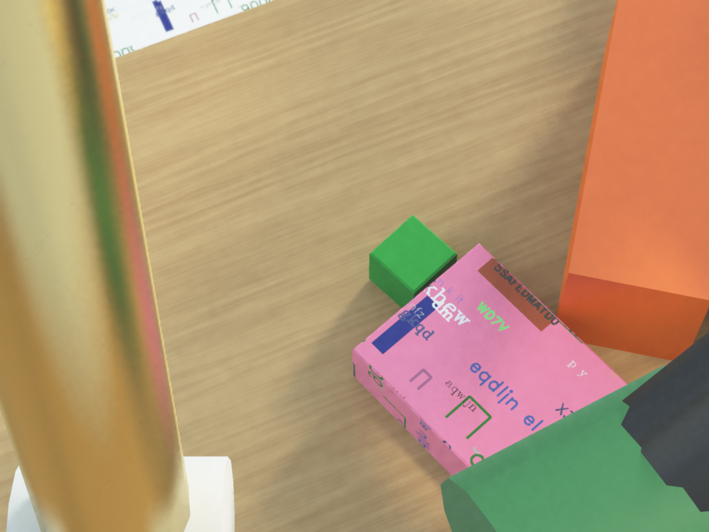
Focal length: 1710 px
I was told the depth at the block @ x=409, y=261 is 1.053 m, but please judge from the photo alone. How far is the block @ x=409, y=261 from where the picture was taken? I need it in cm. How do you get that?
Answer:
True size ≈ 3.5 cm
Edges: (379, 288), (437, 236)
Apparent size = sqrt((437 - 379)^2 + (288 - 236)^2) = 78 px
Depth = focal length * true size / apparent size = 1710 * 3.5 / 78 = 76.7 cm
